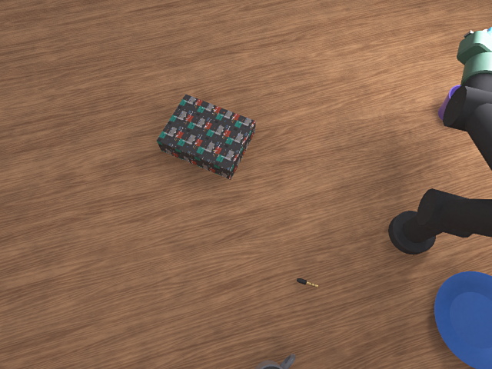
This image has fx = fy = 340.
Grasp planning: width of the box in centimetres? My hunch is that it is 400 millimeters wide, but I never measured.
About 21.7 centimetres

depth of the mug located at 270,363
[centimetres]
About 69.1 centimetres

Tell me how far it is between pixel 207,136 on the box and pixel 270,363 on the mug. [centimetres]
About 54.9 centimetres

